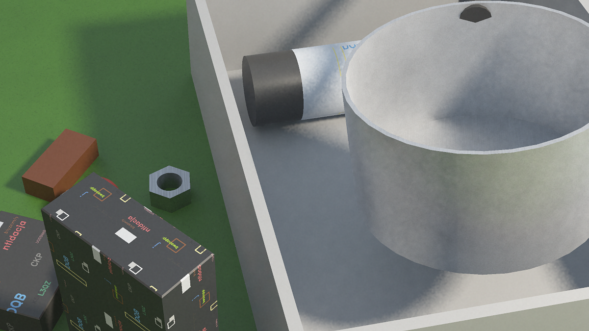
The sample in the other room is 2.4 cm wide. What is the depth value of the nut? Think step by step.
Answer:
Actual size ≈ 3.2 cm
Opposite edges: (149, 190), (190, 188)
Apparent size = √((190 − 149)² + (190 − 188)²) = 41 px
Focal length ≈ 990 px
Distance from the camera = focal length × actual size / apparent size = 990 × 3.2 / 41 = 77.3 cm
